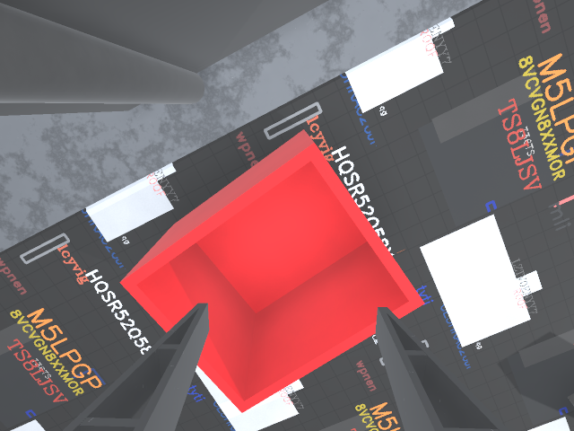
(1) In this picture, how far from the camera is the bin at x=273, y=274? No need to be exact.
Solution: 27 centimeters
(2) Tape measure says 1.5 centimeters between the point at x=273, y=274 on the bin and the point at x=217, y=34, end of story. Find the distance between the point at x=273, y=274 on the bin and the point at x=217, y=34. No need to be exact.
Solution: 1.5 centimeters can't be right. It looks like about 65 centimeters.
